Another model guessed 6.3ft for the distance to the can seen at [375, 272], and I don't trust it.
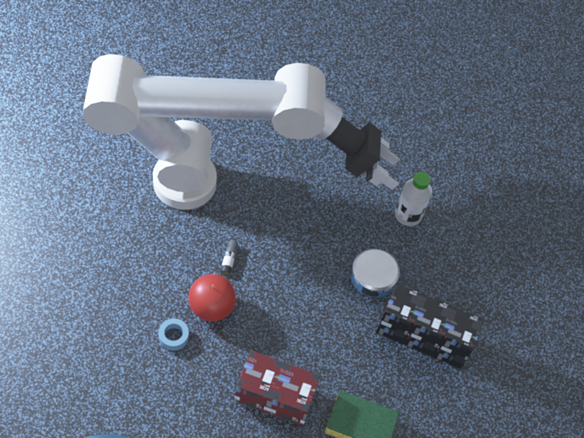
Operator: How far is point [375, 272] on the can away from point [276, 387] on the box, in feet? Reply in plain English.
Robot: I get 1ft.
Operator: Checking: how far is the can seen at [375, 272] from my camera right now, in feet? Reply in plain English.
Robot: 5.5ft from the camera.
